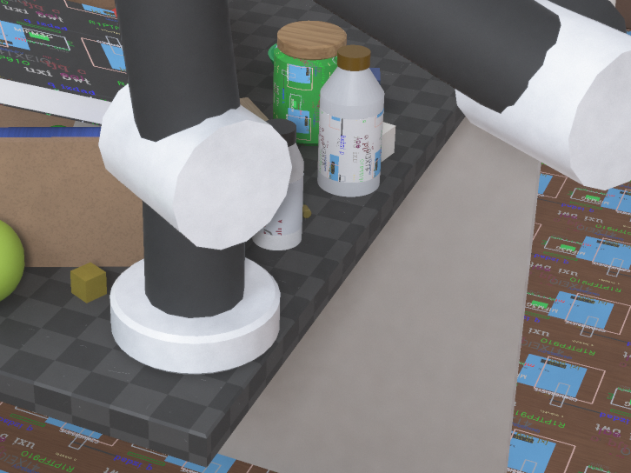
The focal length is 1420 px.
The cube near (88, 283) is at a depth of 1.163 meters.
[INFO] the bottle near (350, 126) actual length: 0.141 meters
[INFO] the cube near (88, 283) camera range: 1.163 meters
